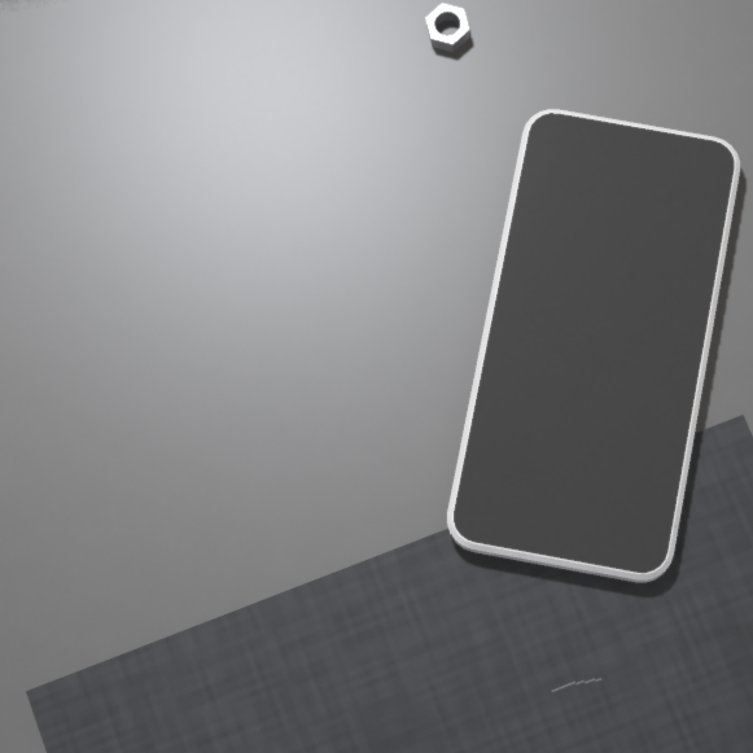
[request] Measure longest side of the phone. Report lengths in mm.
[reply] Around 147 millimetres.
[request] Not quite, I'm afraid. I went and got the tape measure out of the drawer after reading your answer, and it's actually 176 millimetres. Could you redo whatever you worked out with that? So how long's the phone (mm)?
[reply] 176 millimetres.
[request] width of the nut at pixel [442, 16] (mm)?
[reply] Around 16 millimetres.
